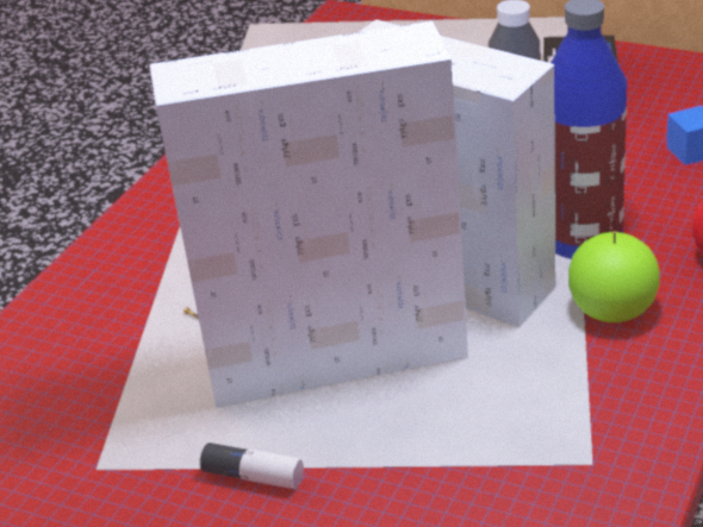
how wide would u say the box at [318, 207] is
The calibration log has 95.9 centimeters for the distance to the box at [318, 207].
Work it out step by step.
Depth ≈ 95.9 cm (your figure)
Endpoints: (182, 236), (457, 190)
Size in pixels = √((457 − 182)² + (236 − 190)²) = 279 px
Focal length ≈ 1400 px
Actual size = depth × size in pixels / focal length = 95.9 × 279 / 1400 = 19.1 cm
